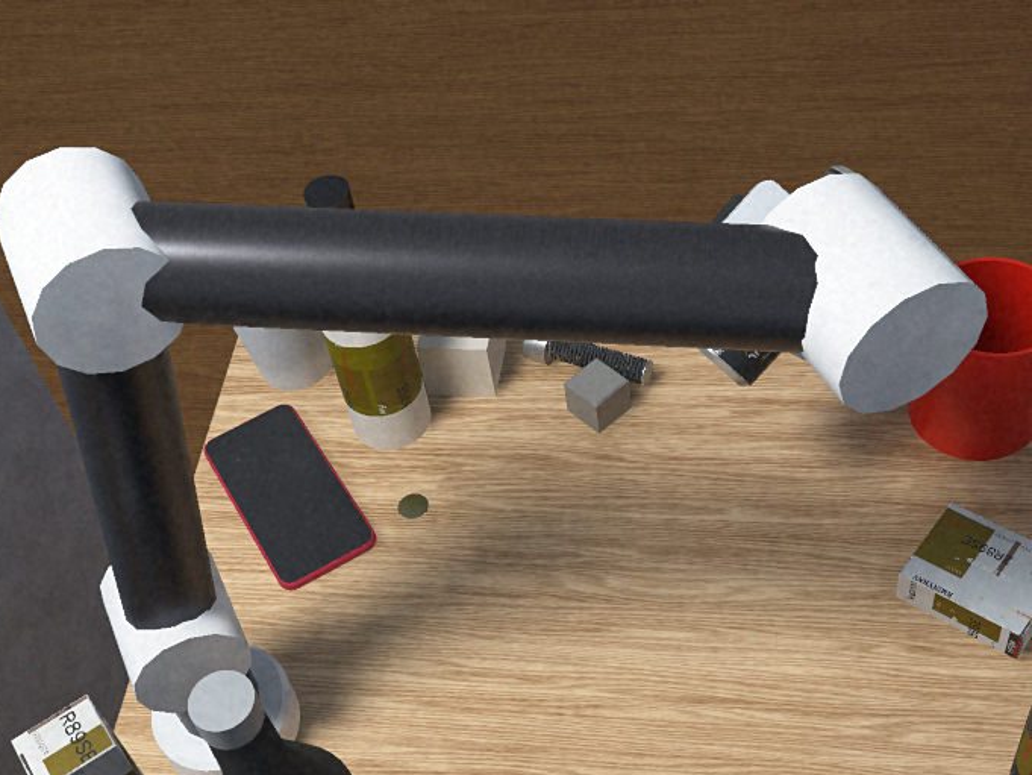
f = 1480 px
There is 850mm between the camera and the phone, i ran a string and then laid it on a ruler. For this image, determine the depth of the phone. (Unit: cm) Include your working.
Depth ~ 85.0 cm (from the question)
Answer: 85.0 cm
